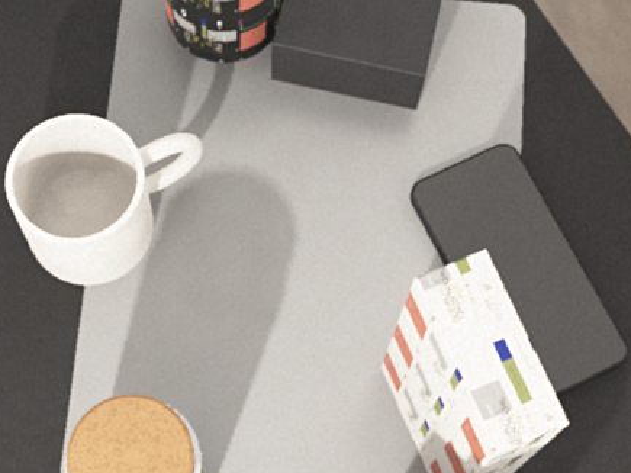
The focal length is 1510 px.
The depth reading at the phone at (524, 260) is 867 mm.
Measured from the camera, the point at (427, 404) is 761 mm away.
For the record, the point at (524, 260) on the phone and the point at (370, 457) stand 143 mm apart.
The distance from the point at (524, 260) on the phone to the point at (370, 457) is 143 mm.
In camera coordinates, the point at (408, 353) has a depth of 756 mm.
